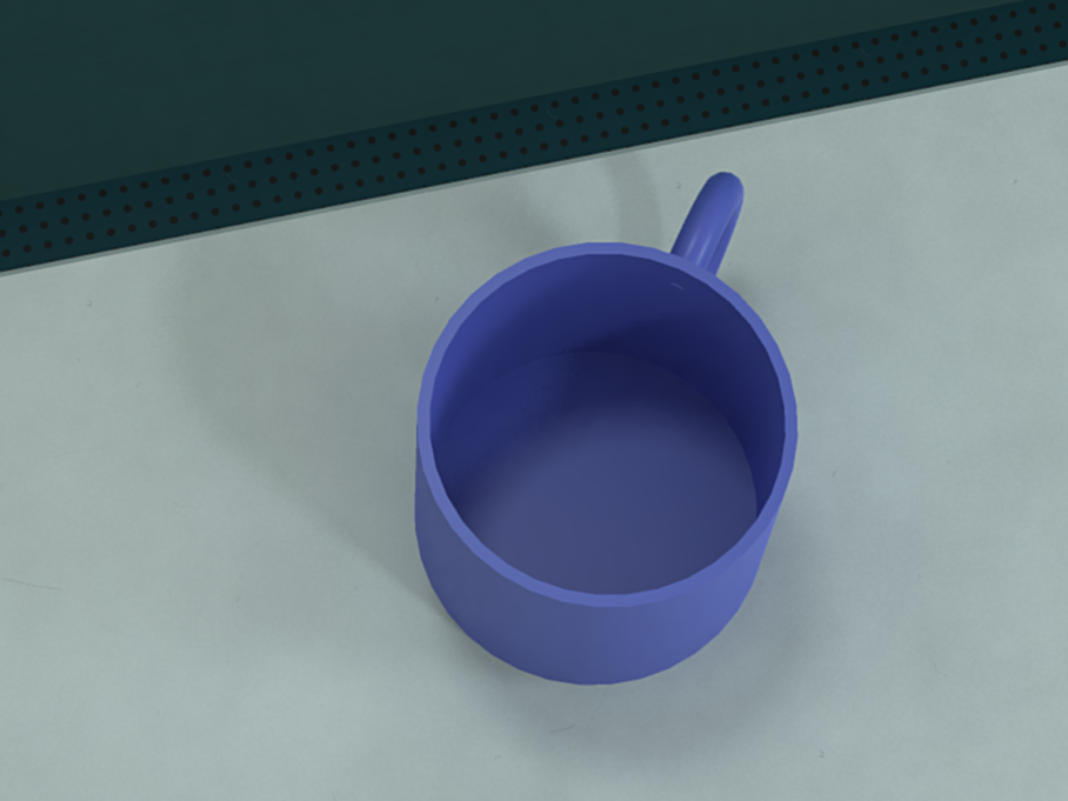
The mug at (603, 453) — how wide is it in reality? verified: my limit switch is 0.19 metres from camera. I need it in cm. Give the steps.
Depth ~ 96.4 cm
Endpoints: (415, 490), (795, 397)
Apparent span = sqrt((795 - 415)**2 + (490 - 397)**2) = 391 px
Focal length ~ 4010 px
Real span = depth * apparent span / focal length = 96.4 * 391 / 4010 = 9.4 cm
